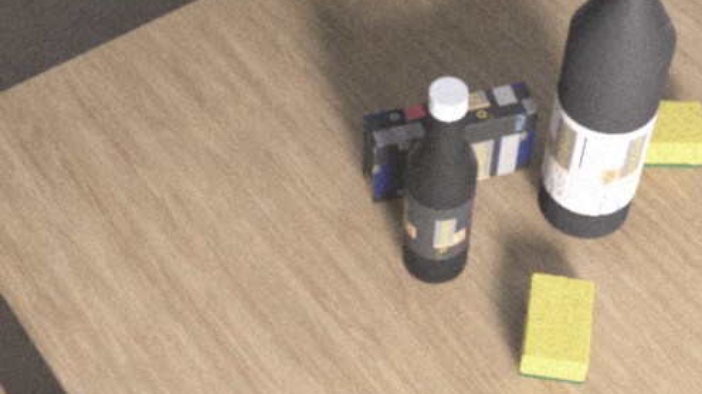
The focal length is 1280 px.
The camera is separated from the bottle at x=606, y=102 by 104.1 centimetres.
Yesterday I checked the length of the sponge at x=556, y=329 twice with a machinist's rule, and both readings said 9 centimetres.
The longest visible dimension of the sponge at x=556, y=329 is 9 centimetres.
